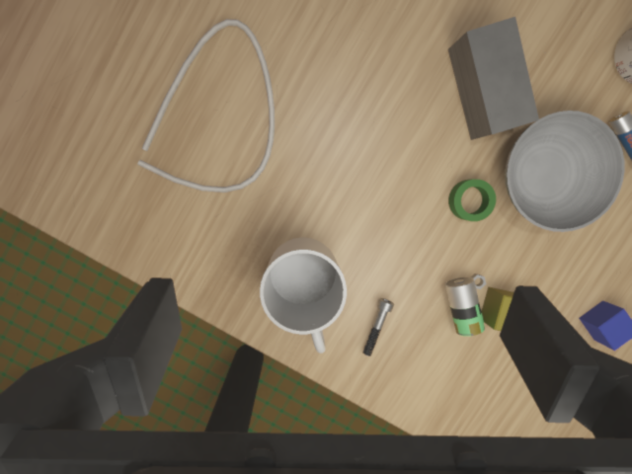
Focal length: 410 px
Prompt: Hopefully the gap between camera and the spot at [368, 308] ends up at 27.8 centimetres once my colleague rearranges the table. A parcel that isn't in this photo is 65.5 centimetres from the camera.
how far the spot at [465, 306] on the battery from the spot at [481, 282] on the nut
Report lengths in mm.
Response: 46 mm

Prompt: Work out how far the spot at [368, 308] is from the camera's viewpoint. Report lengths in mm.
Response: 495 mm

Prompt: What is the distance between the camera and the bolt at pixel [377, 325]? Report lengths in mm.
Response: 483 mm

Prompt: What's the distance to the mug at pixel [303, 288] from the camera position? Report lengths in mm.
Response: 485 mm

